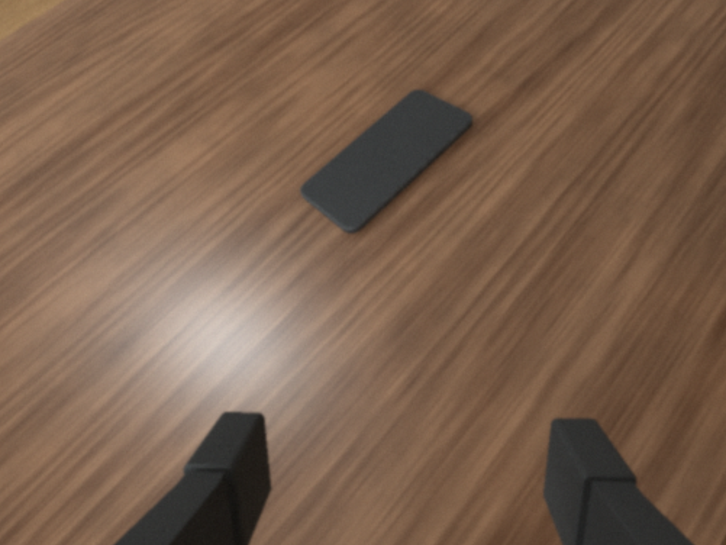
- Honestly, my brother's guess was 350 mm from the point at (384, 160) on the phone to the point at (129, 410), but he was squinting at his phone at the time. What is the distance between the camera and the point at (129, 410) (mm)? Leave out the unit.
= 312
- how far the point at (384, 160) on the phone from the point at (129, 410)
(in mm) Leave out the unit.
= 273
